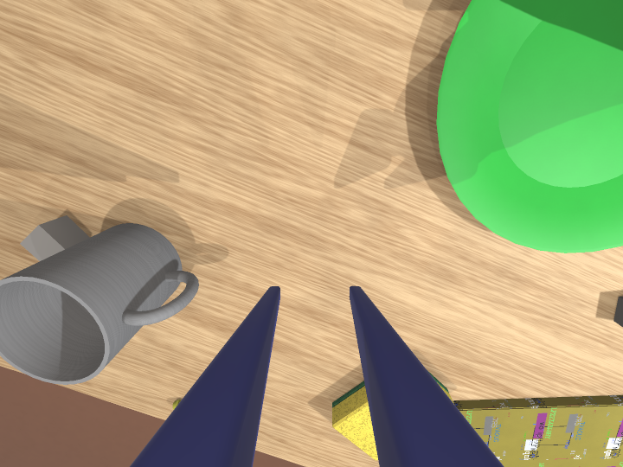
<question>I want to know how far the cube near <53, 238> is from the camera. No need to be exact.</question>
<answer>26 cm</answer>
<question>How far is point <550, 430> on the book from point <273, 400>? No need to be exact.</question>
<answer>30 cm</answer>
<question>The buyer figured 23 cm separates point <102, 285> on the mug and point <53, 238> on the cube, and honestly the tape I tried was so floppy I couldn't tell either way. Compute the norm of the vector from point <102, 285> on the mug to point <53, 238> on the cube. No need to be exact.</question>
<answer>10 cm</answer>
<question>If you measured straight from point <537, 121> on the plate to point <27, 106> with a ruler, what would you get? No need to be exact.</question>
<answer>41 cm</answer>
